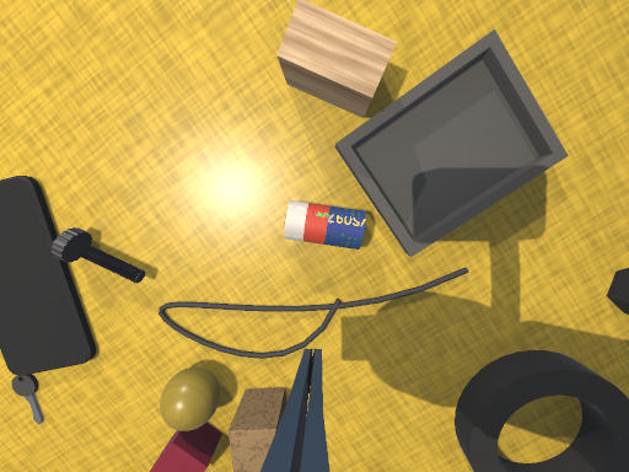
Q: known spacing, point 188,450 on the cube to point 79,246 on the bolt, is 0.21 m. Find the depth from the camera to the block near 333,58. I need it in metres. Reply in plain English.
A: Seen from the camera, the block near 333,58 lies at a depth of 0.2 m.
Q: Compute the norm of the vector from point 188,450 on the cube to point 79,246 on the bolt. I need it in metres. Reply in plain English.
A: From point 188,450 on the cube to point 79,246 on the bolt it is 0.21 m.
